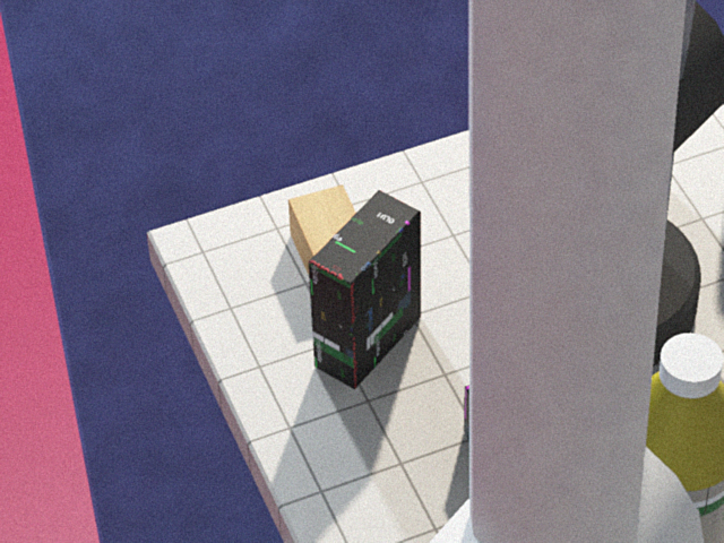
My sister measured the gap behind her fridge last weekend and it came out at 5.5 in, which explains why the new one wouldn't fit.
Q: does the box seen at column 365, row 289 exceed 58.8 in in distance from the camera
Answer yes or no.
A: No
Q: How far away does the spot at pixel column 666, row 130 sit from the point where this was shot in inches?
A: 35
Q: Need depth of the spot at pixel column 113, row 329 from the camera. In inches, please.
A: 76.9
